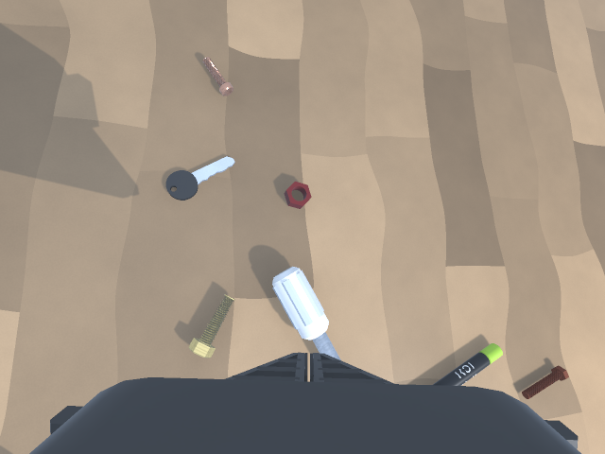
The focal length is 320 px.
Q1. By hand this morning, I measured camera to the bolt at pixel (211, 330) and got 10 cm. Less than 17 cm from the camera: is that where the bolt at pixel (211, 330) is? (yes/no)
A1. Yes

